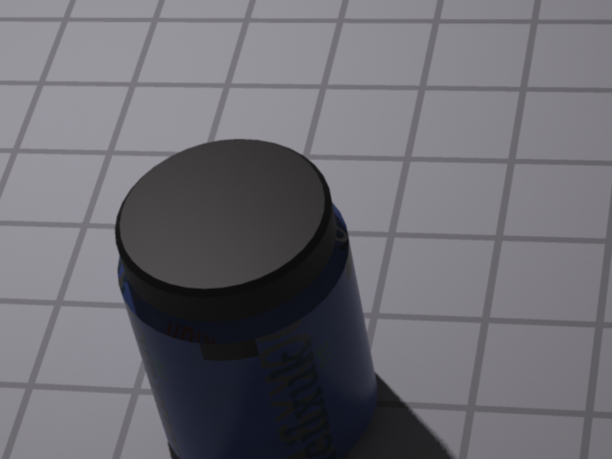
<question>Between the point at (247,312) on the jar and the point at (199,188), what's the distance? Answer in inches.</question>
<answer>1.9</answer>
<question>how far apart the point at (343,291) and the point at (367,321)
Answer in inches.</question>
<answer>3.5</answer>
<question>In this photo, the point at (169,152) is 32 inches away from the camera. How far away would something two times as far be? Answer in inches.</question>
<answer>64</answer>
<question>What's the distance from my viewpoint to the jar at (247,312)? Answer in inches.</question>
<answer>24.9</answer>
